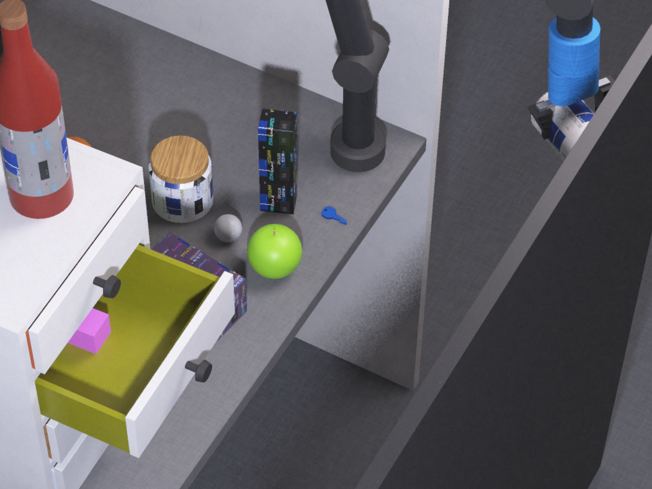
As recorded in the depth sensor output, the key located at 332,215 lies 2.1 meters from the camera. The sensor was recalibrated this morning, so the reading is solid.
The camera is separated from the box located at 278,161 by 2 meters.
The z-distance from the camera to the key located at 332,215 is 2.1 meters.
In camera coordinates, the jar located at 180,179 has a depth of 2 meters.
